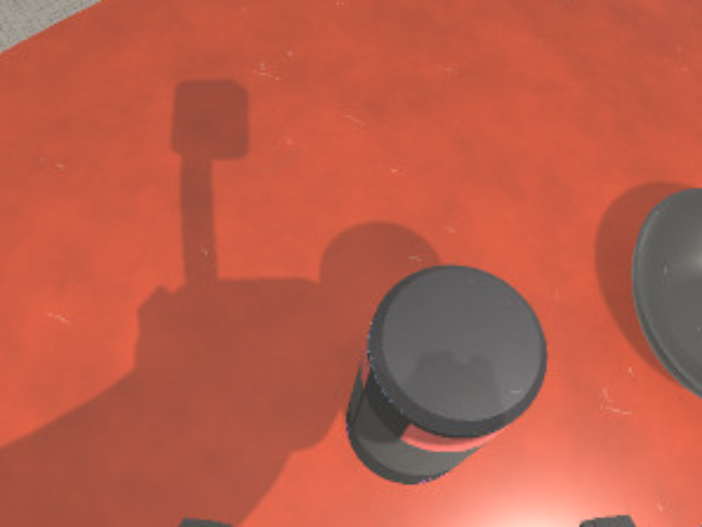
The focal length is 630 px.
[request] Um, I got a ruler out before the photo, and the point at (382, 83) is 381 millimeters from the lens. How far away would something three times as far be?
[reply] That would be 1143 millimeters.
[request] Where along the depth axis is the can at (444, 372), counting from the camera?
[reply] Depth: 183 millimeters.
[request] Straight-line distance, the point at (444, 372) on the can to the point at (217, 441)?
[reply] It comes to 132 millimeters.
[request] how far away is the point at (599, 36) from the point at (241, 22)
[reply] It comes to 265 millimeters.
